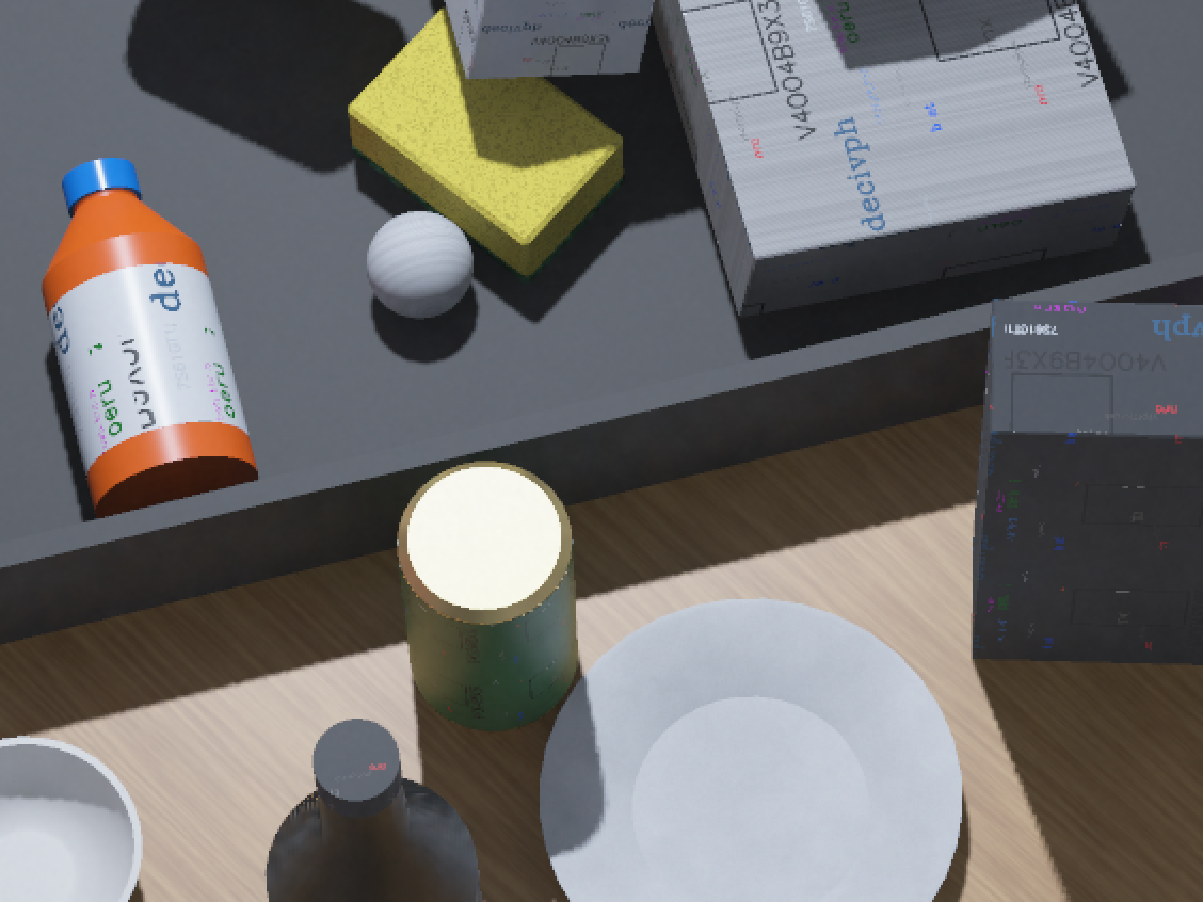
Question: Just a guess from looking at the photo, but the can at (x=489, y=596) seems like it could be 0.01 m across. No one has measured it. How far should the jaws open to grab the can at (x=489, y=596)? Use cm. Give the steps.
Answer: Distance from the camera ≈ 257.4 cm
Endpoints: (404, 604), (572, 589)
Span in pixels = √((572 - 404)² + (604 - 589)²) = 169 px
Focal length ≈ 6850 px
Real span = distance from the camera · span in pixels / focal length = 257.4 · 169 / 6850 = 6.4 cm
